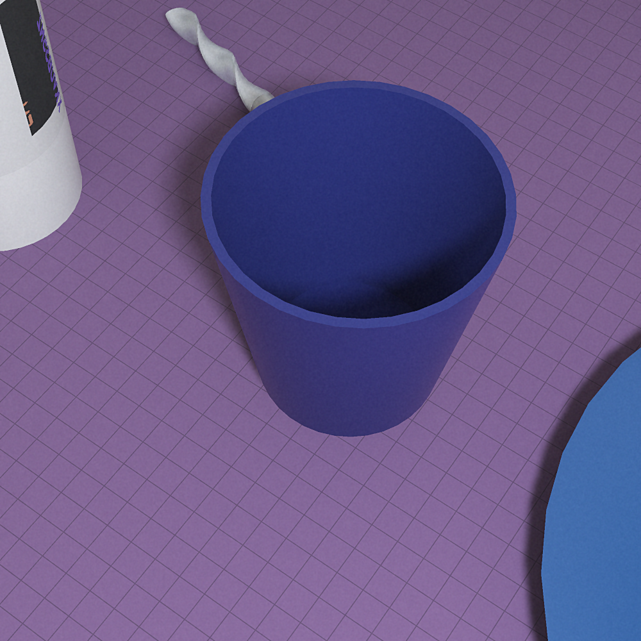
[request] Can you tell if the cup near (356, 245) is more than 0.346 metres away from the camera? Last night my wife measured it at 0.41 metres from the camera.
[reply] Yes
